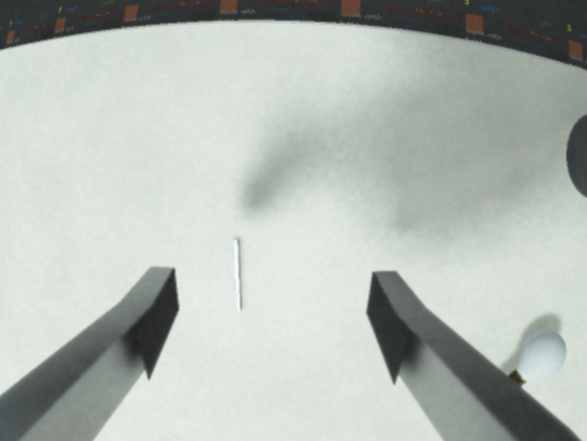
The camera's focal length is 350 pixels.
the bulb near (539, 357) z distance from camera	0.14 meters
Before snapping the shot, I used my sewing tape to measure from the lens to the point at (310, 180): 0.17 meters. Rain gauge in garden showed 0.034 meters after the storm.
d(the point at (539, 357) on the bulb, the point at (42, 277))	0.32 meters
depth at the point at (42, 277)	0.22 meters
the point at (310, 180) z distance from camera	0.17 meters
